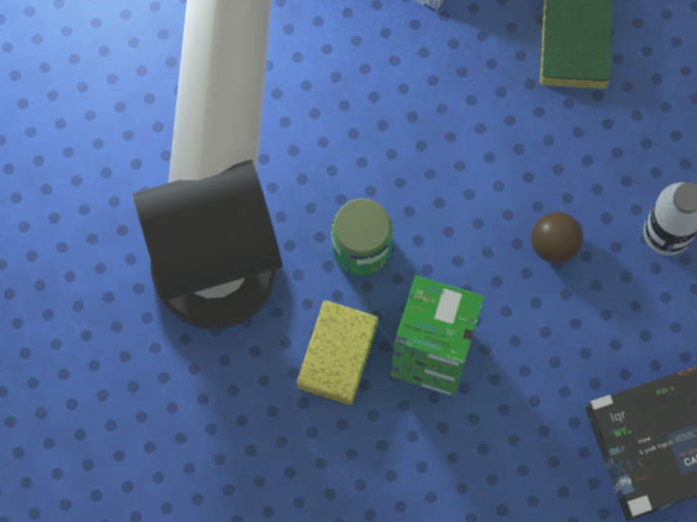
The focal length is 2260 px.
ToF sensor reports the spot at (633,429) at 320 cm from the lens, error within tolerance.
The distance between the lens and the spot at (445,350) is 303 cm.
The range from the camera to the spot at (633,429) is 320 cm.
